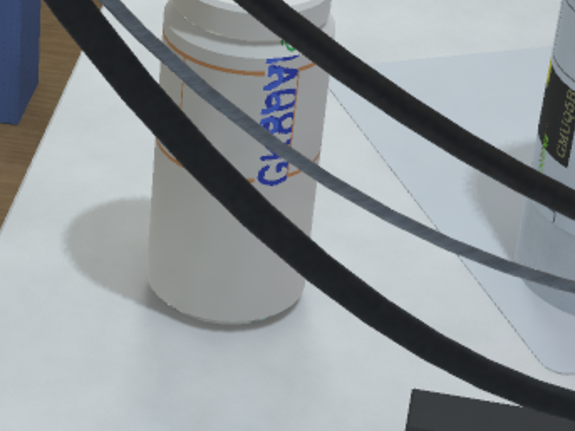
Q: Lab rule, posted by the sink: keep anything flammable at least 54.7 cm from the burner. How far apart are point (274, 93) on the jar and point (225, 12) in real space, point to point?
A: Roughly 3.9 cm.
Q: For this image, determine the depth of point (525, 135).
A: Around 97.6 cm.
